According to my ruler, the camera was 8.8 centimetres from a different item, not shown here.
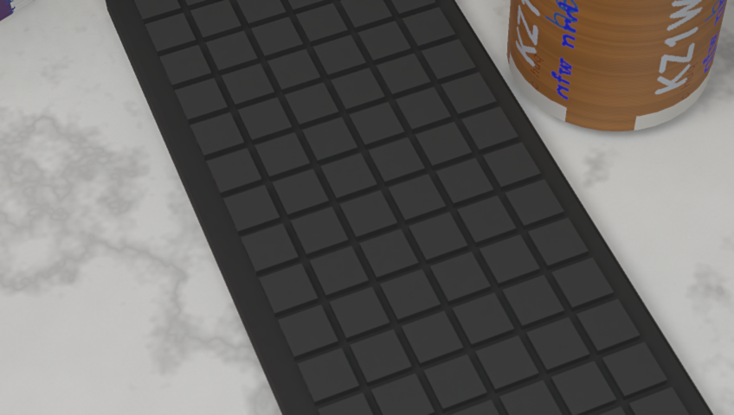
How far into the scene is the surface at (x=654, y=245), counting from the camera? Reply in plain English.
Around 57.2 centimetres.

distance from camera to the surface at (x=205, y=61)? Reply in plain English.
Its depth is about 60.9 centimetres.

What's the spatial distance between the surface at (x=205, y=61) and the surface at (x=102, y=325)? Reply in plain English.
It comes to 11.6 centimetres.

